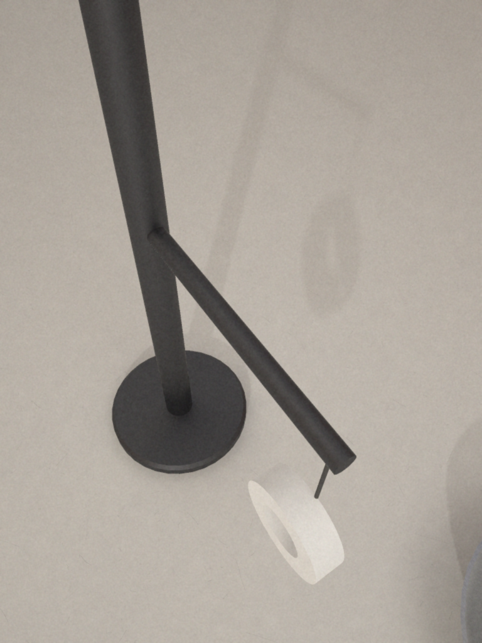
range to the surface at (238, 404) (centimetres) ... 48.8
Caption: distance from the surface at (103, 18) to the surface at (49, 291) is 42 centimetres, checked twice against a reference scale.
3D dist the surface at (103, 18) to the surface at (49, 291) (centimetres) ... 42
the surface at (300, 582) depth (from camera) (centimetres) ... 41.2
